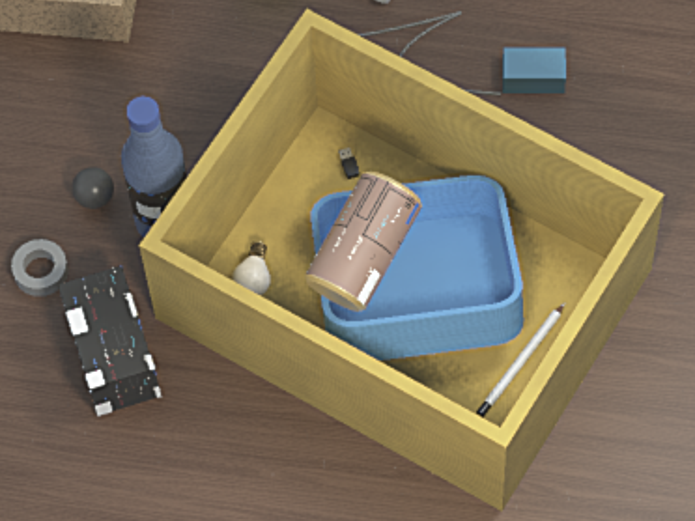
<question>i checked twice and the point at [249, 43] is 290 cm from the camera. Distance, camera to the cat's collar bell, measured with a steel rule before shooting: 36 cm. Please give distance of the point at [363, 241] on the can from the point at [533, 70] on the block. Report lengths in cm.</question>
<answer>34</answer>
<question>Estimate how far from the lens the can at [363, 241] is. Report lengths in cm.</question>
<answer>262</answer>
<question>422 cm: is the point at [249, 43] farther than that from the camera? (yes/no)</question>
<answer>no</answer>
